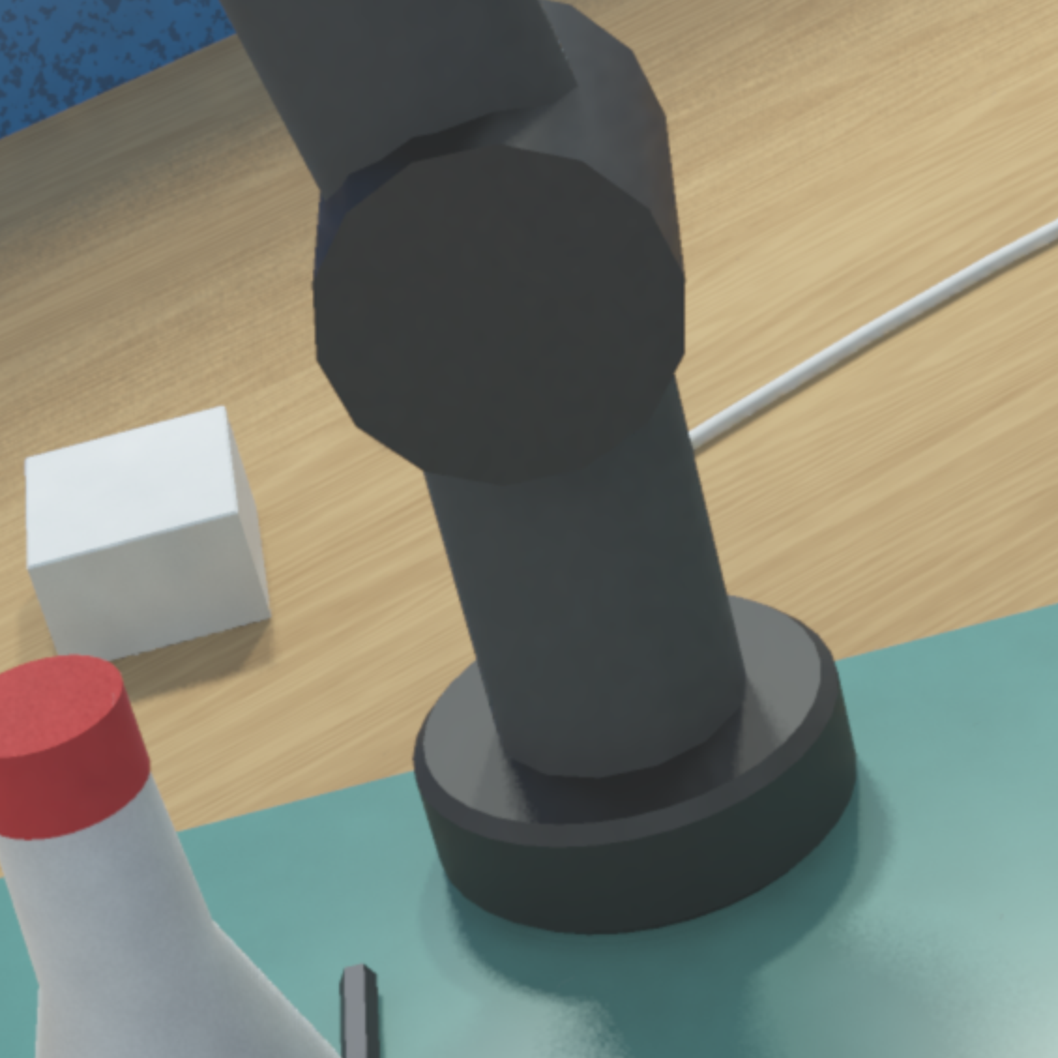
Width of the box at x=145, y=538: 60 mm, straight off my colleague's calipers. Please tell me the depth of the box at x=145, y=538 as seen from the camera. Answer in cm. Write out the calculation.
Real size = 6.0 cm (as stated)
Edges: (28, 570), (256, 509)
Apparent size = √((256 - 28)² + (570 - 509)²) = 236 px
Focal length ≈ 3540 px
Distance = focal length × real size / apparent size = 3540 × 6.0 / 236 = 90.0 cm
